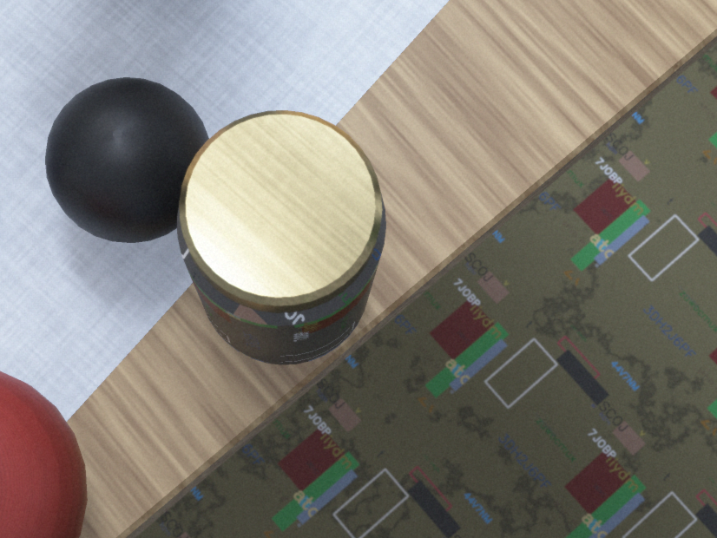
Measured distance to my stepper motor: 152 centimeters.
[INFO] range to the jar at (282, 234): 32.4 centimeters
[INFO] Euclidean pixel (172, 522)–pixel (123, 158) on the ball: 91.9 centimeters
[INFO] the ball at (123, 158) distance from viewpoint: 38.1 centimeters
